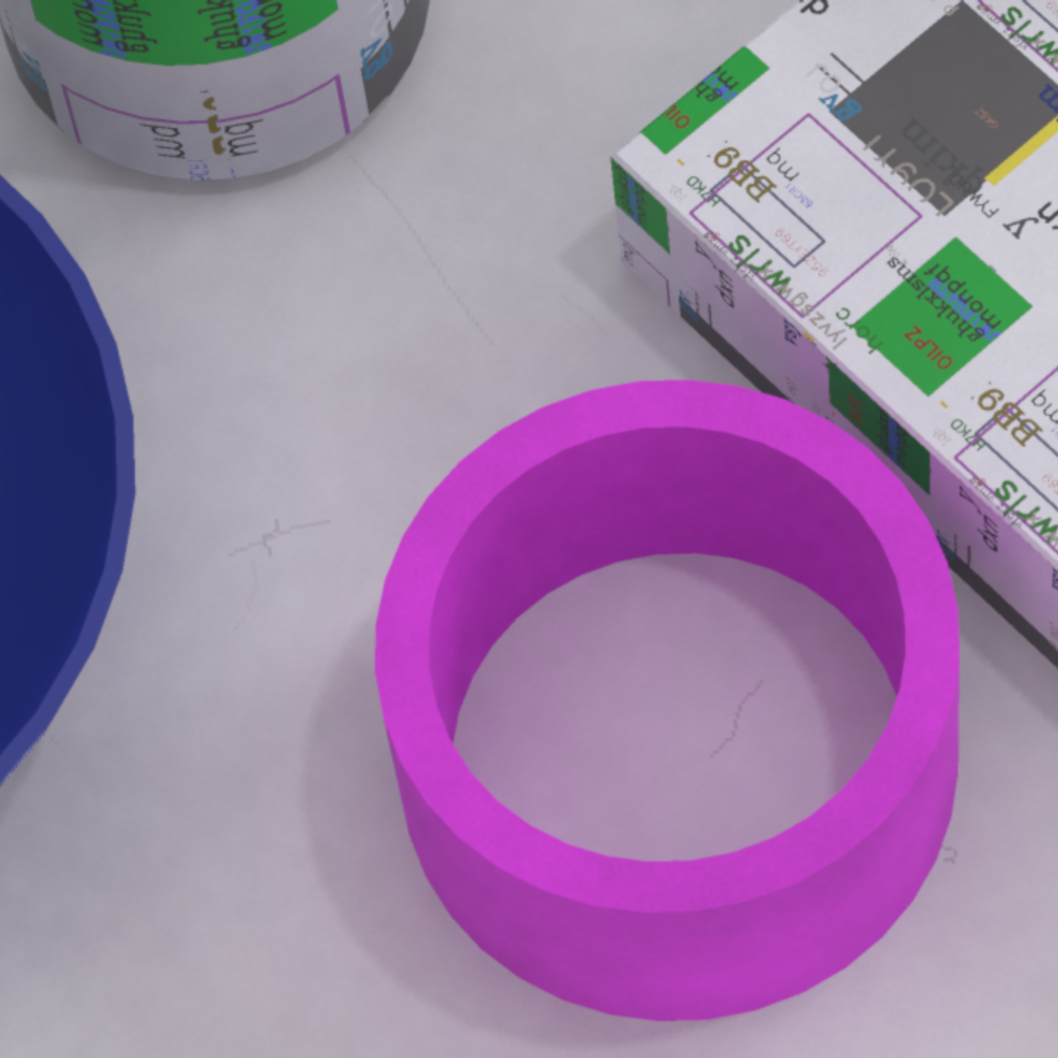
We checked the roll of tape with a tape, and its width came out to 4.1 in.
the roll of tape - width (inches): 4.1
